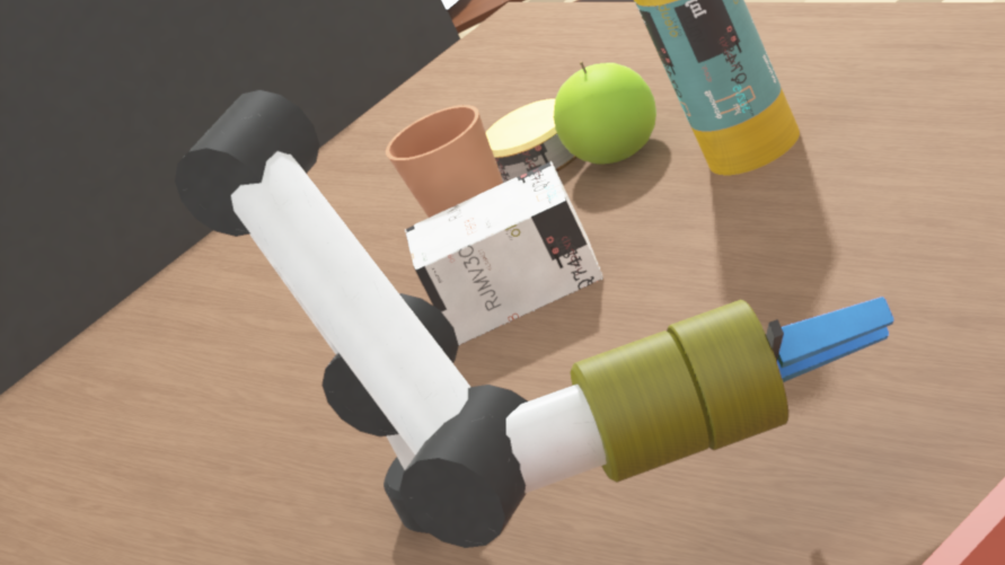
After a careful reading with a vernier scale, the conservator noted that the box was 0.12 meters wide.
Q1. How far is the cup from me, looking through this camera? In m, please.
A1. about 2.04 meters

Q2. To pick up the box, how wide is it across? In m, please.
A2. 0.12 meters

